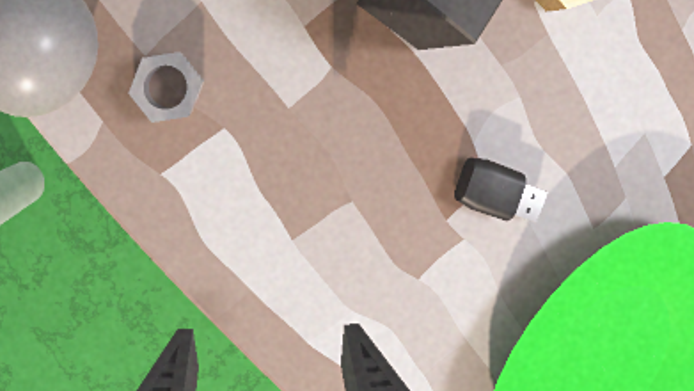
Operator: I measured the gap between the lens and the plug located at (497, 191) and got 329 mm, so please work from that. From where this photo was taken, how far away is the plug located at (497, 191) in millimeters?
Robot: 329
